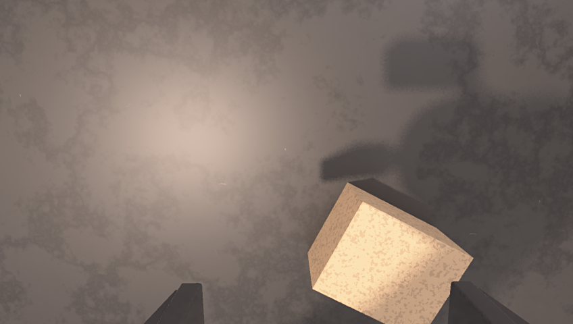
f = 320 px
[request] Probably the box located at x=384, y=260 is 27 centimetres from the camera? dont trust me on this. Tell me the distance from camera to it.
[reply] approximately 22.7 centimetres
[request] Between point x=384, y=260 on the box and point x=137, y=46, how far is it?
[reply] approximately 25.2 centimetres
